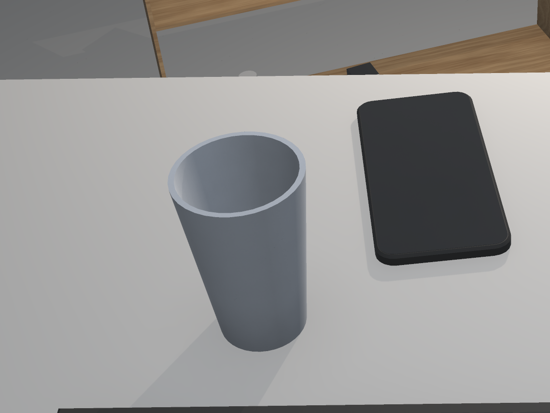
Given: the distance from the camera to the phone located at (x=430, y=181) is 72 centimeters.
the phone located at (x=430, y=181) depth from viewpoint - 72 centimeters.
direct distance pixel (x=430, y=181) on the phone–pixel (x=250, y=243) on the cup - 20 centimeters.
